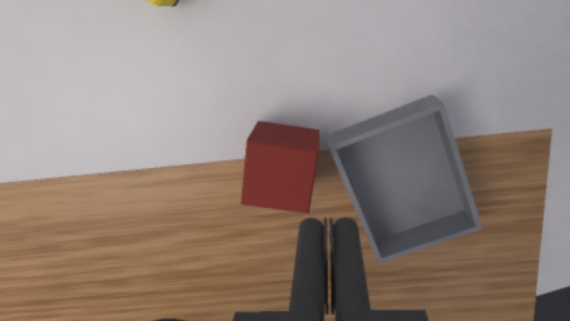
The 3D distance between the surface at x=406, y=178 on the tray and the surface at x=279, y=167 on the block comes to 10.9 centimeters.
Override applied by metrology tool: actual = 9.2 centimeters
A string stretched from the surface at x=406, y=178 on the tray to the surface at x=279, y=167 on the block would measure 9.2 centimeters.
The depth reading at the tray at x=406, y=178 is 24.2 centimeters.
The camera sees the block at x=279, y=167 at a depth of 20.6 centimeters.
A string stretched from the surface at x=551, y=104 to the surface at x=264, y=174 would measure 18.6 centimeters.
